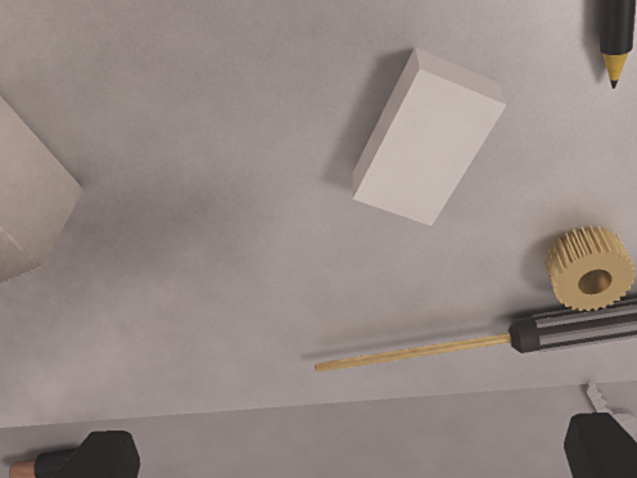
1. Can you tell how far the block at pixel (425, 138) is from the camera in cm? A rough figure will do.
The block at pixel (425, 138) sits about 19 centimeters away.
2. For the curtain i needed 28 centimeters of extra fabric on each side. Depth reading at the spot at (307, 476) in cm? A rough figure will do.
About 32 centimeters.
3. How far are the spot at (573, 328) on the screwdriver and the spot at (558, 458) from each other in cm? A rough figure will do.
~10 centimeters
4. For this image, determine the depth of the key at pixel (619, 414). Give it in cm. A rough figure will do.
Depth: 28 centimeters.
